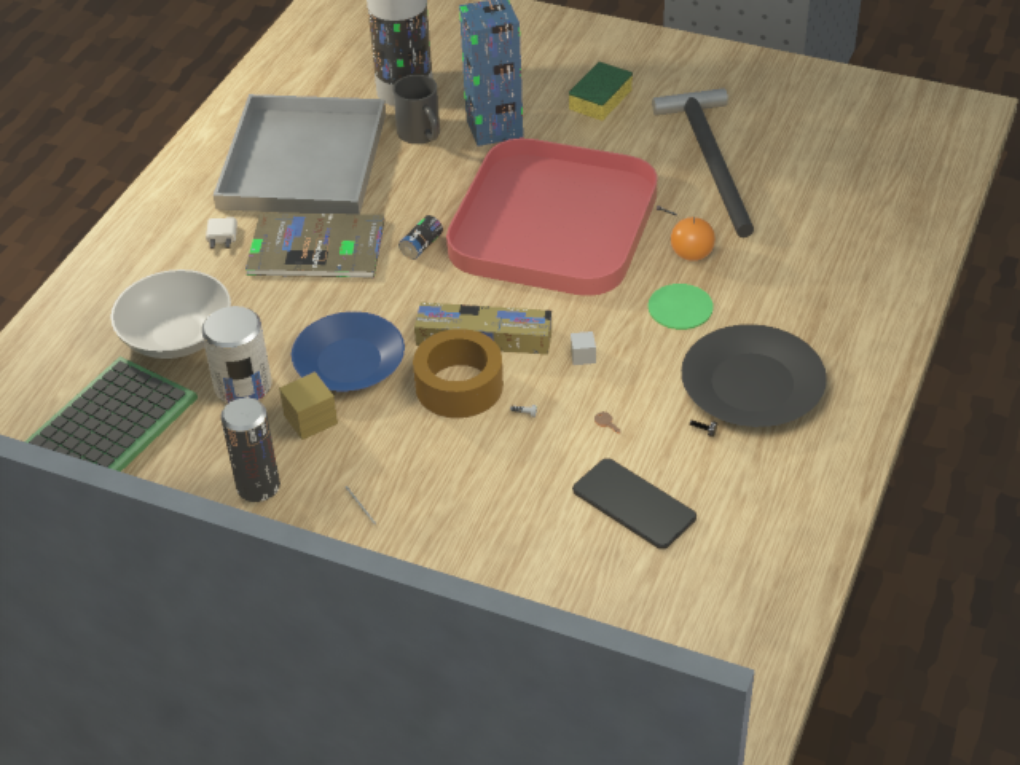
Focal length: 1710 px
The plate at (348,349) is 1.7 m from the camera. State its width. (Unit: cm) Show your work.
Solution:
Depth = 170.0 cm (from the question)
Endpoints: (292, 350), (404, 350)
Size in the image = 404 - 292 = 112 px
Real size = depth * size in the image / focal length = 170.0 * 112 / 1710 = 11.1 cm
